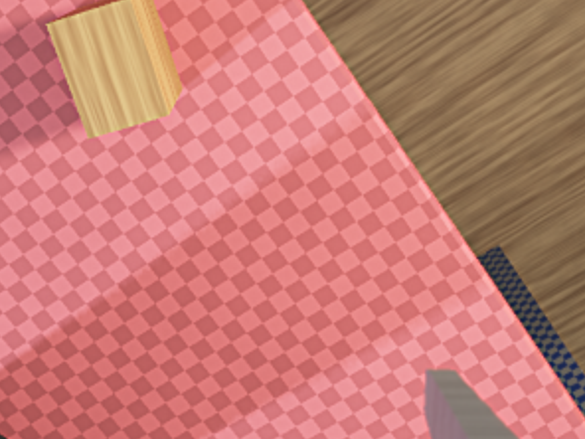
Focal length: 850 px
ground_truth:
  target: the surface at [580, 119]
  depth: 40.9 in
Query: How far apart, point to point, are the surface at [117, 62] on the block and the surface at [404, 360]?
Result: about 7 in
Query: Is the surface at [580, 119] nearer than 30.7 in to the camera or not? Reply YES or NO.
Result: NO
